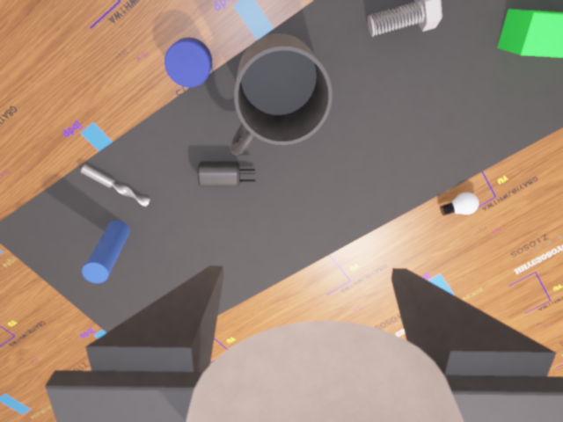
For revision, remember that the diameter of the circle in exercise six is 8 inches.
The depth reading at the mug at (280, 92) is 17 inches.
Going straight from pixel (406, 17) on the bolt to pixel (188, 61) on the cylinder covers 8 inches.
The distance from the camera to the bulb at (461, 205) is 20 inches.
